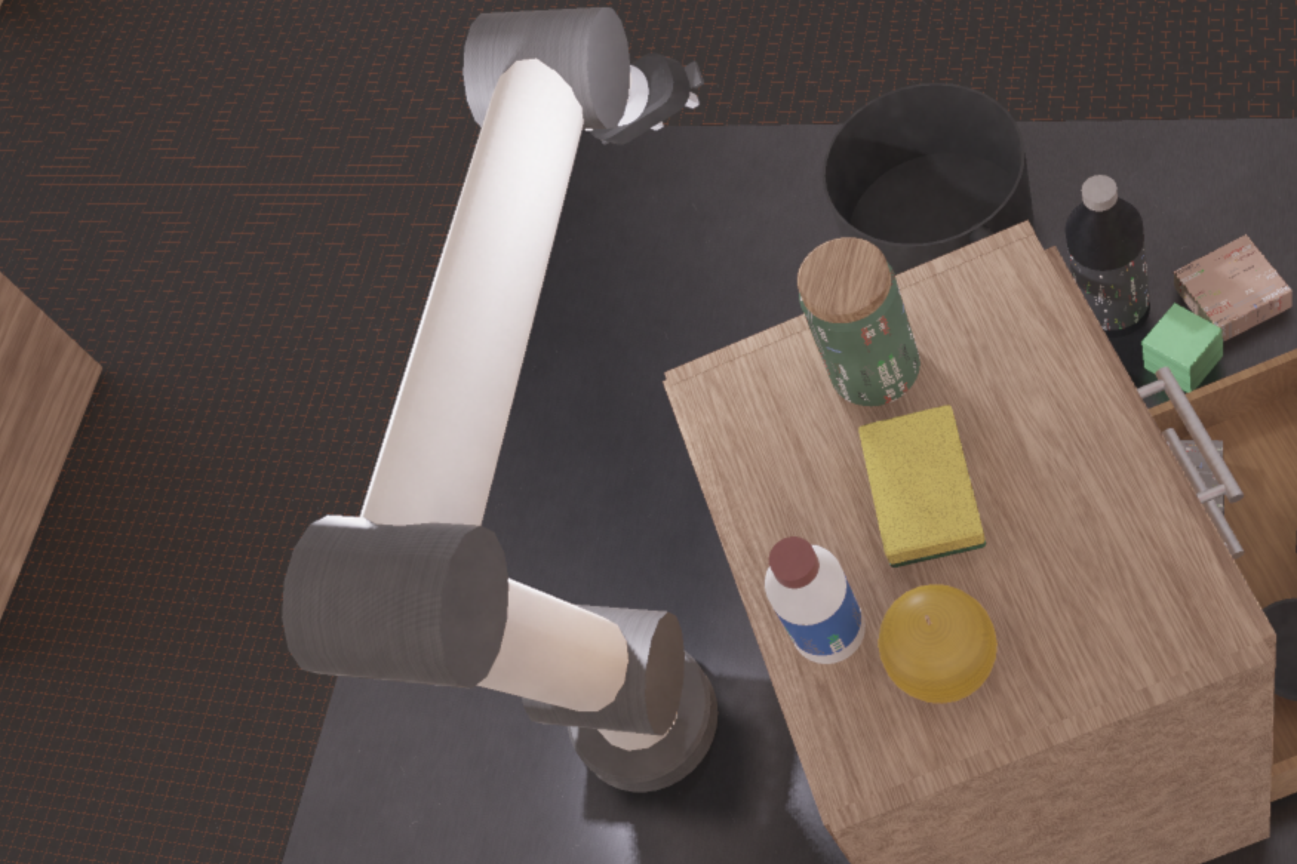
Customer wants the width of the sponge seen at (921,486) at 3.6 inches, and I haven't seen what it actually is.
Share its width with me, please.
about 2.6 inches
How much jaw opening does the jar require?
about 2.5 inches
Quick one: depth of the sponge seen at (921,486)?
about 46.7 inches
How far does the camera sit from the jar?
about 45.9 inches
